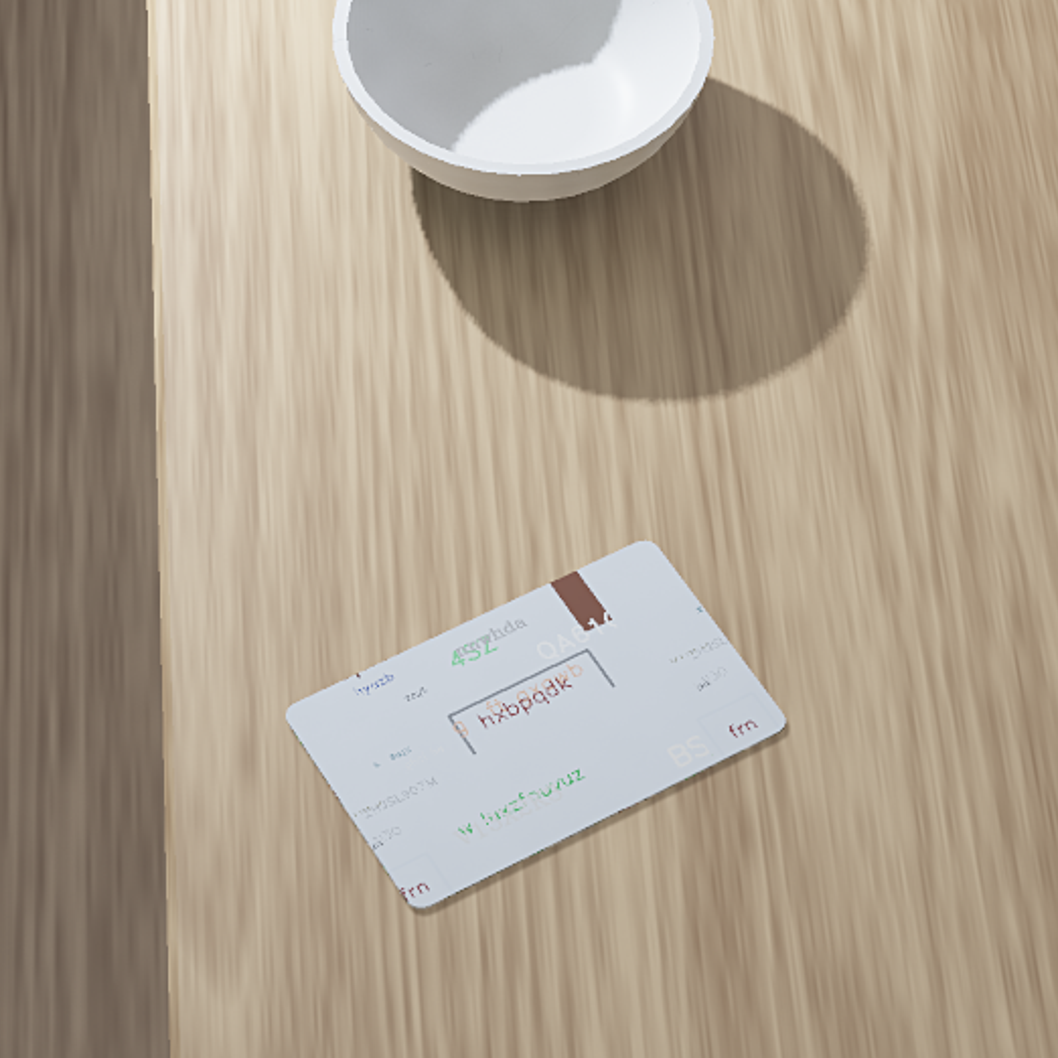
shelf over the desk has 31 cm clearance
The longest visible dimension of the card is 8 cm.
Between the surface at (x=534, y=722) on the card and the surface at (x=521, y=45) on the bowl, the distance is 18 cm.
